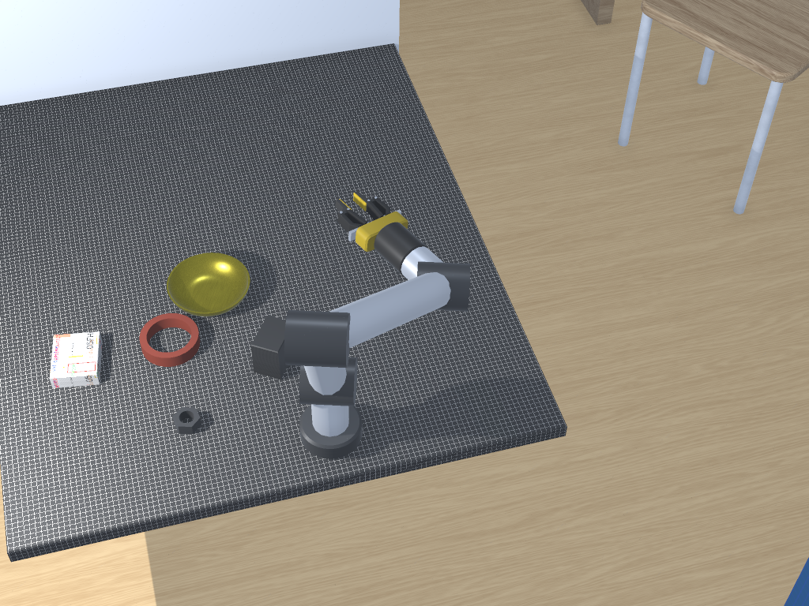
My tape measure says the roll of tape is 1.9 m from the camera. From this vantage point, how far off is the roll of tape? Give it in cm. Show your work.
Distance ≈ 190.0 cm, as given
So the depth is 190.0 cm.
